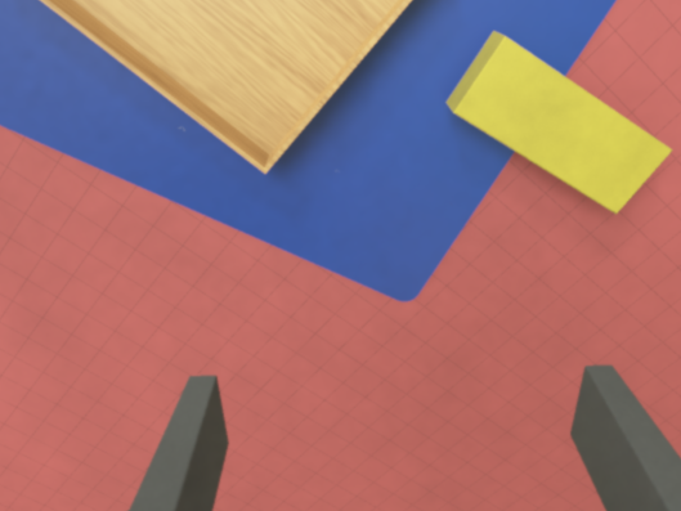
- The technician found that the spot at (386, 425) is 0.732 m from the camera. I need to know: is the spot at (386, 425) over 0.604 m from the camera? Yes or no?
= yes
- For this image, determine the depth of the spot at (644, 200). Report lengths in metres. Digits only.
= 0.579
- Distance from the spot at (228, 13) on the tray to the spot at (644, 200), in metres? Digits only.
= 0.458
